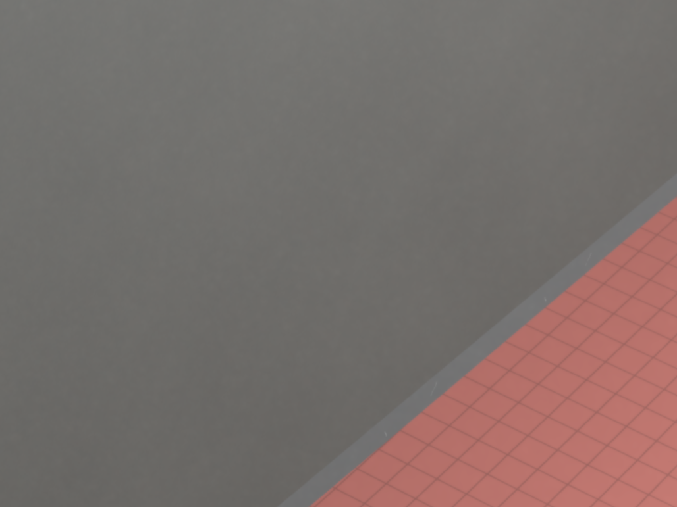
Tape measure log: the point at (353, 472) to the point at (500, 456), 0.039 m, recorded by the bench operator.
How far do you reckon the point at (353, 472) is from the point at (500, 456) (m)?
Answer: 0.039 m
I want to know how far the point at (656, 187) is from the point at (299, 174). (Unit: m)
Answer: 0.15 m
